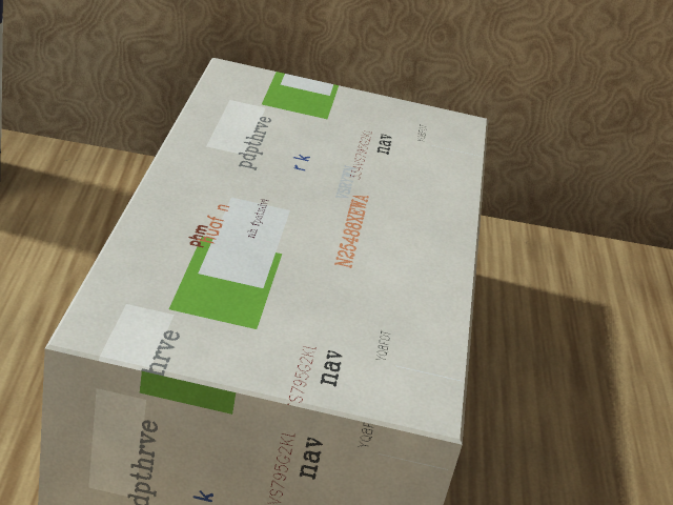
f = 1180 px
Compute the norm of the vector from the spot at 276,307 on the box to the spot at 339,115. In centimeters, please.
Straight line: 11.1 cm.
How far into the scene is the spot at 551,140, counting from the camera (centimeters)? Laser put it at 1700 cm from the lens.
1700 cm can't be right. It looks like about 53.6 cm.
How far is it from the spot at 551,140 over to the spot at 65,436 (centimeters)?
It's about 31.3 cm.
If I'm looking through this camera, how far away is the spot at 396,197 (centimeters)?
It's roughly 35.5 cm from the lens.
